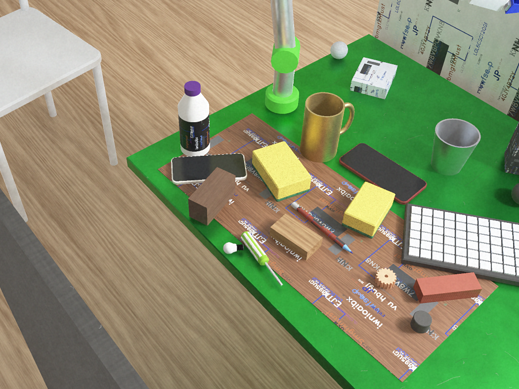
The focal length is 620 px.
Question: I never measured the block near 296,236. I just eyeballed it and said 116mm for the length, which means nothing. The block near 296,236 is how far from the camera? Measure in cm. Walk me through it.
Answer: Actual size ≈ 8.5 cm
Edge pixels: (275, 223), (316, 250)
Apparent size = √((316 - 275)² + (250 - 223)²) = 49 px
Depth = focal length × actual size / apparent size = 620 × 8.5 / 49 = 107.6 cm
